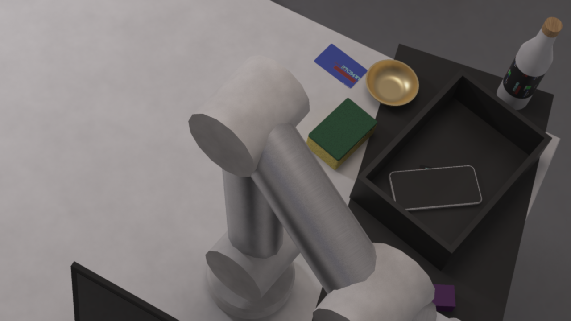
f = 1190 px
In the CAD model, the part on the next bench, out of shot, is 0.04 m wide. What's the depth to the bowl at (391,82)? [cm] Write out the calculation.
Actual size ≈ 9.5 cm
Endpoints: (366, 82), (418, 82)
Apparent size = 418 − 366 = 52 px
Distance from the camera = focal length × actual size / apparent size = 1190 × 9.5 / 52 = 217.4 cm
